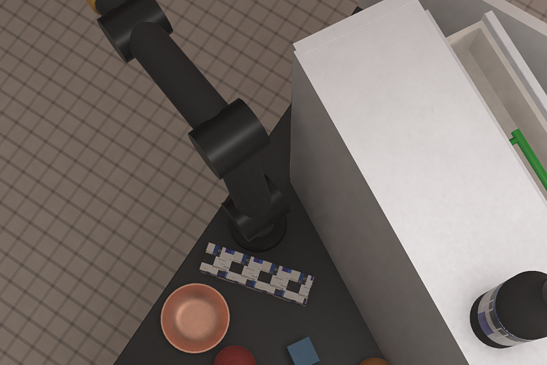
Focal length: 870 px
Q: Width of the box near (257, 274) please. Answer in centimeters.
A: 5.2 centimeters
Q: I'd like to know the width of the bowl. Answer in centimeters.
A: 11.6 centimeters
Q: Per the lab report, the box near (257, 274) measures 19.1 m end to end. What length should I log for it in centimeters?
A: 19.1 m can't be right. It looks like about 19.1 centimeters.
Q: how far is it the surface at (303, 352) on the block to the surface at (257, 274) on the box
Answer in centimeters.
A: 15.3 centimeters
